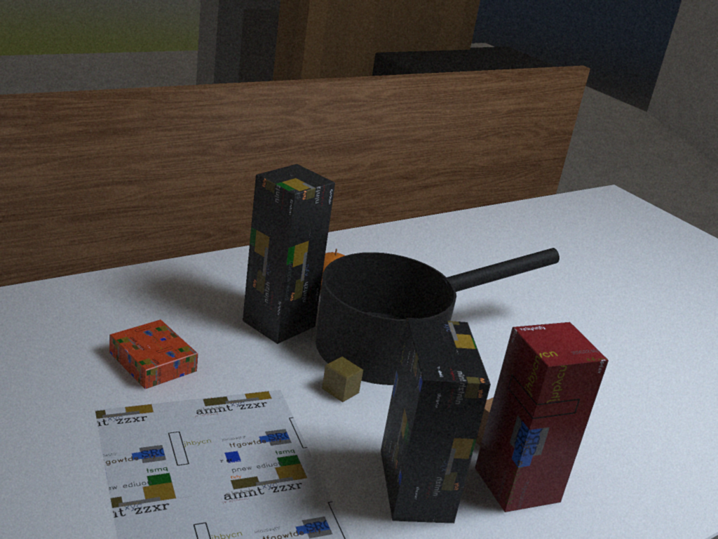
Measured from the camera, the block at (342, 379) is 99.5 centimetres away.
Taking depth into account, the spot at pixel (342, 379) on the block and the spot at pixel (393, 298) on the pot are 21.3 centimetres apart.
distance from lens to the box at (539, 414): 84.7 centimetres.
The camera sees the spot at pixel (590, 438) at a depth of 103.9 centimetres.
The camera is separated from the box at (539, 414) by 84.7 centimetres.
